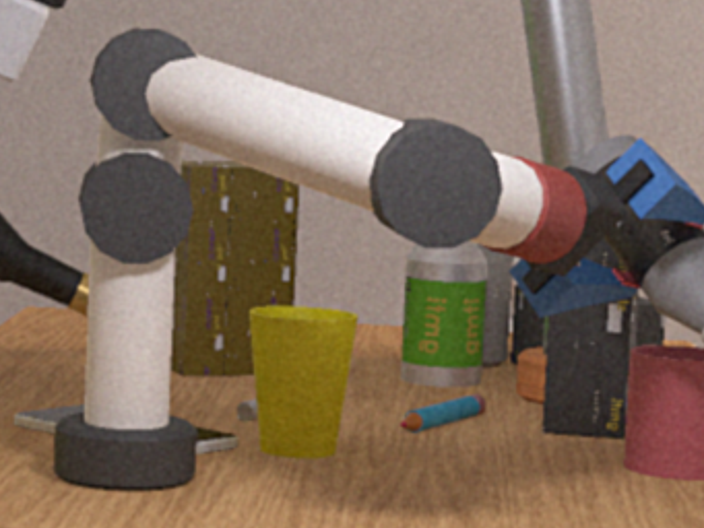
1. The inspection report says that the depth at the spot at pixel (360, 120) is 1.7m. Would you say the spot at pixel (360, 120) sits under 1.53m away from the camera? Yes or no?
no
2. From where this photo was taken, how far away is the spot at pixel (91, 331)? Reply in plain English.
It's 1.86m away.
